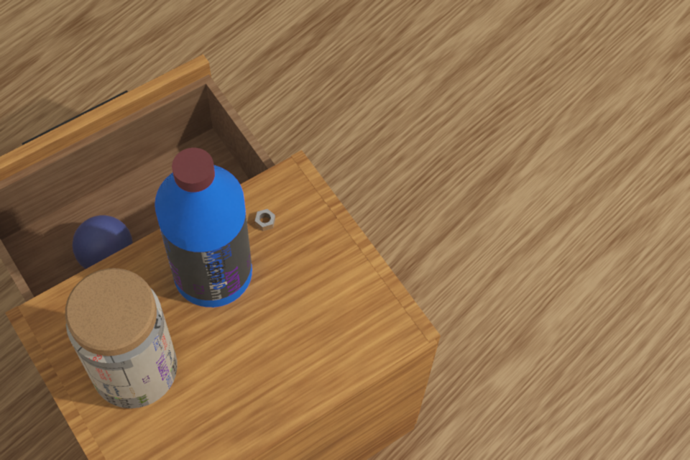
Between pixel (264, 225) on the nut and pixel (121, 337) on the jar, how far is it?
roughly 21.7cm
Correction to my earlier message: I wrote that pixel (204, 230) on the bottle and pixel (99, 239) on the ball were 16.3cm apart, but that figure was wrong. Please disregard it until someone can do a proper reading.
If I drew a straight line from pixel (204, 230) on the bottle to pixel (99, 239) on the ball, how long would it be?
Close to 24.2cm.
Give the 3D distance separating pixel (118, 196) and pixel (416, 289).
That's roughly 34.1cm.
